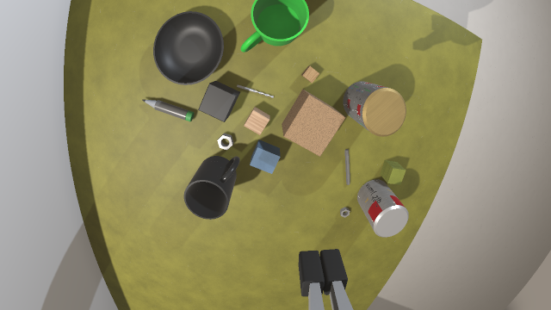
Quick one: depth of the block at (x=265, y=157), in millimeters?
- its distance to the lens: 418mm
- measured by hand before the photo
418
